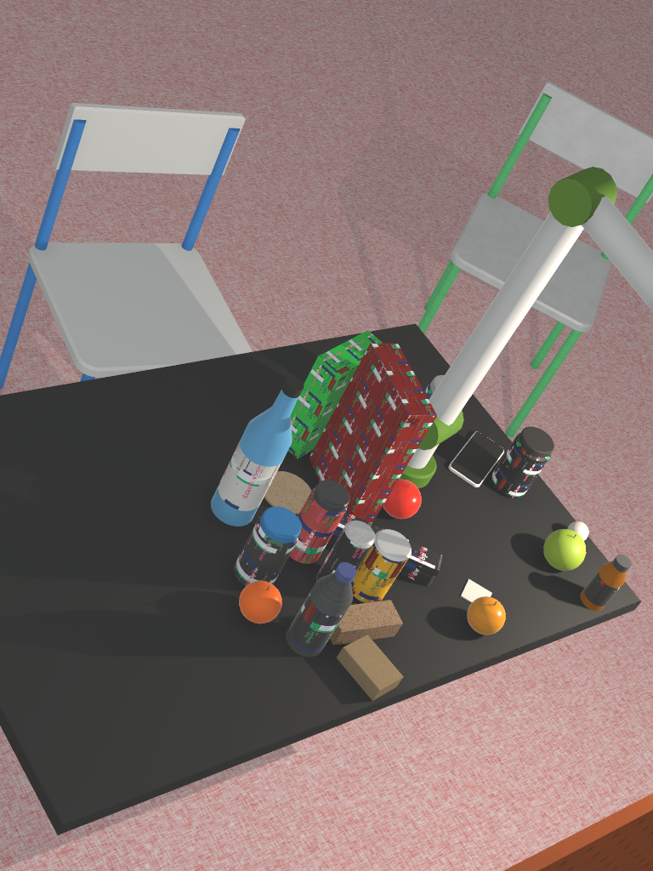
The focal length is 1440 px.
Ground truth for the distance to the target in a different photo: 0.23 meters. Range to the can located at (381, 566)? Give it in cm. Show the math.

True span ≈ 13.1 cm
Opposite edges: (364, 601), (399, 532)
Apparent span = sqrt((399 - 364)^2 + (601 - 532)^2) = 77 px
Depth = focal length * true span / apparent span = 1440 * 13.1 / 77 = 245.0 cm
